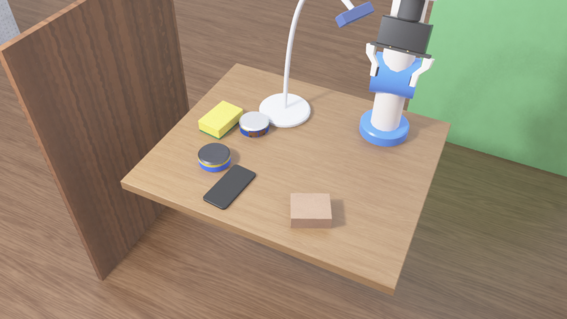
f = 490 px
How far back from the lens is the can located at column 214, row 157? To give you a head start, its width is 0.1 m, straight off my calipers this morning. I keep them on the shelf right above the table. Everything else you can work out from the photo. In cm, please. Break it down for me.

Physical size ≈ 10.0 cm (as stated)
Edges: (198, 157), (230, 157)
Size in the image = 230 − 198 = 32 px
Depth = focal length × physical size / size in the image = 490 × 10.0 / 32 = 153.1 cm
